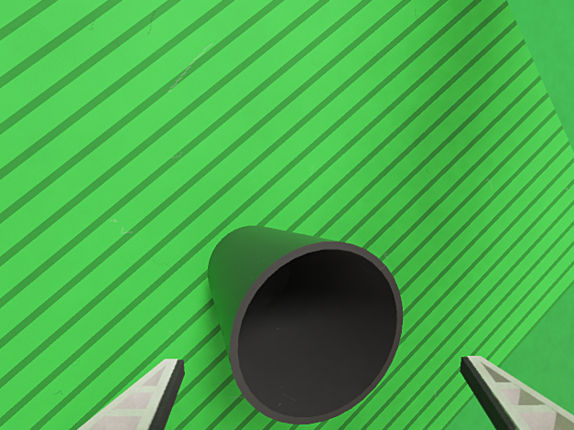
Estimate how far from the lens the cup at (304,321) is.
9 in.
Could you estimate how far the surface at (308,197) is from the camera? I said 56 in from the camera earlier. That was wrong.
10.2 in.
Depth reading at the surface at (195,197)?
9.2 in.
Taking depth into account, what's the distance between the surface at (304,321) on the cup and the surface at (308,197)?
2.9 in.
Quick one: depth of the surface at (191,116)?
8.9 in.
